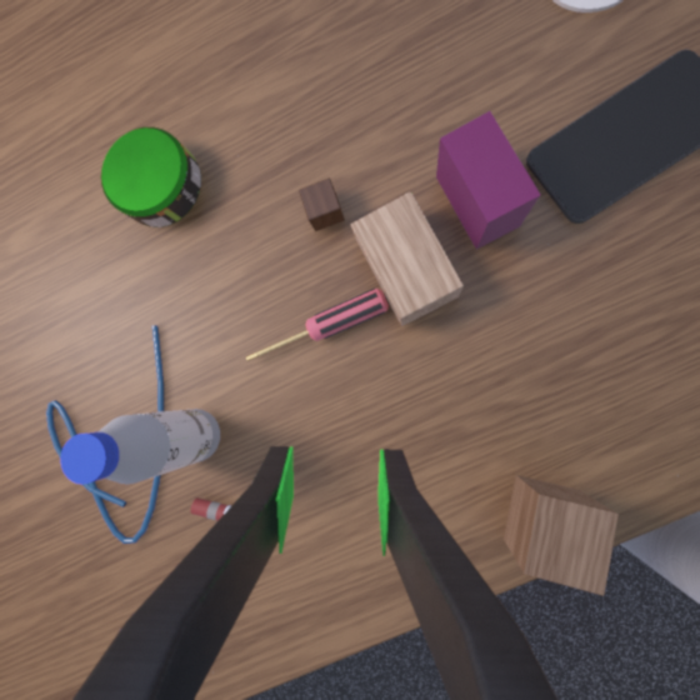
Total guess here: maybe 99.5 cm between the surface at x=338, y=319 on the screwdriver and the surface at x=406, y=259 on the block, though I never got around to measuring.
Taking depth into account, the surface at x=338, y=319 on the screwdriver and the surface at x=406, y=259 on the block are 7.6 cm apart.
